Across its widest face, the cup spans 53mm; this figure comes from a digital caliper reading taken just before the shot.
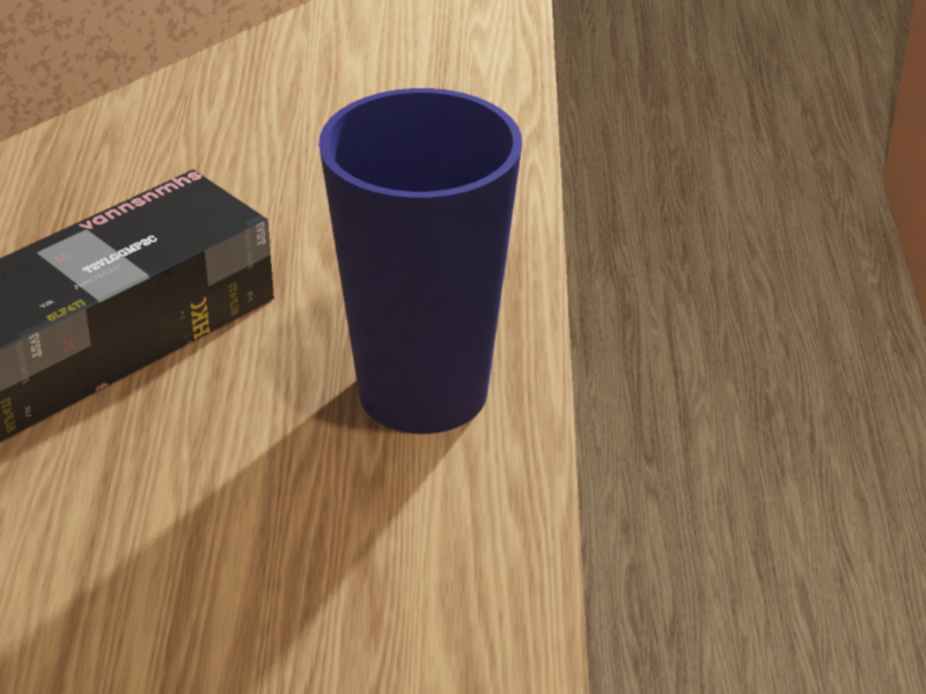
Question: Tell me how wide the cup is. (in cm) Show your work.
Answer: Real size = 5.3 cm (as stated)
Answer: 5.3 cm
